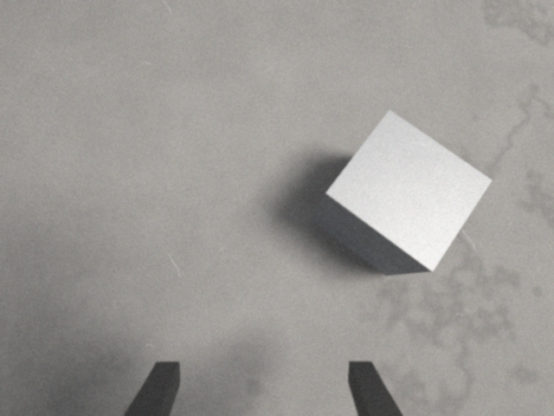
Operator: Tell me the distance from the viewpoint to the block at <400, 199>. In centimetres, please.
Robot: It's roughly 14 centimeters from the lens.
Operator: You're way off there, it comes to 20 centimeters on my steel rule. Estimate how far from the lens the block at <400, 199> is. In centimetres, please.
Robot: That's given as 20 centimeters.
